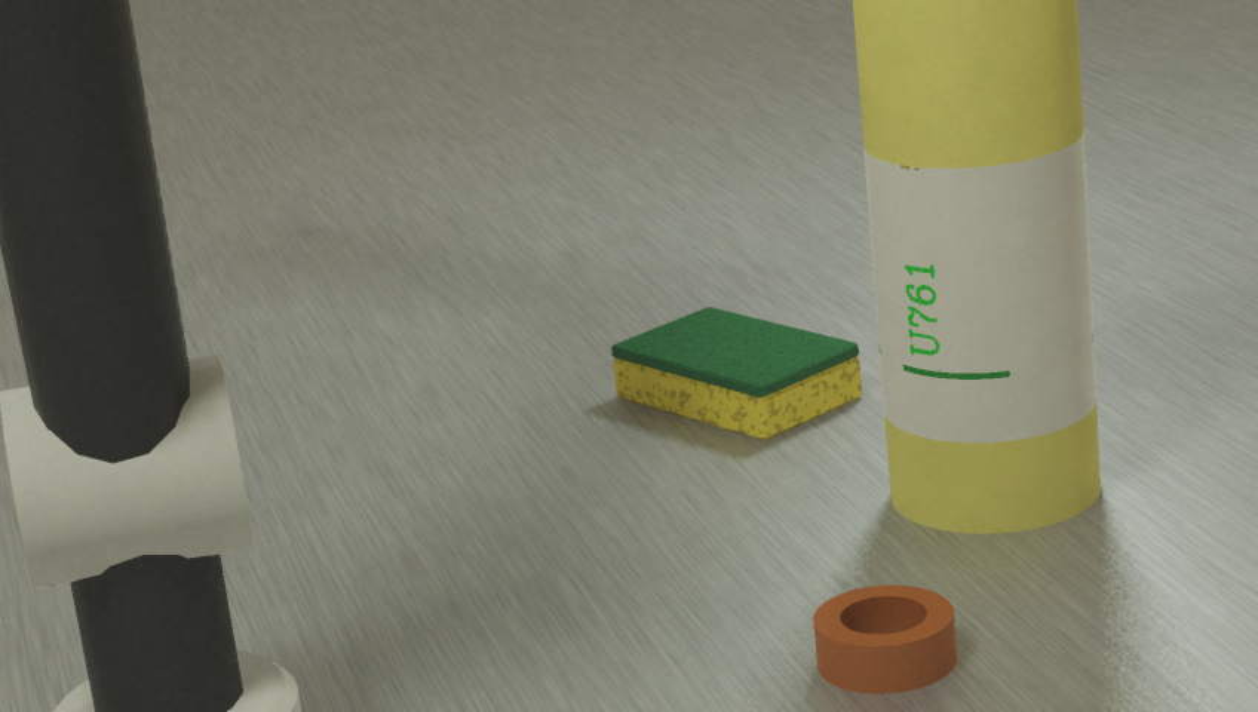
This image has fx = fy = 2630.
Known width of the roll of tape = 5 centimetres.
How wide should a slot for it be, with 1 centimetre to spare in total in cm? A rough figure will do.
6 centimetres
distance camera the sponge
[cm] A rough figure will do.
120 centimetres
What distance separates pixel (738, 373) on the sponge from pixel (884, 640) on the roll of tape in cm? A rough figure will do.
27 centimetres
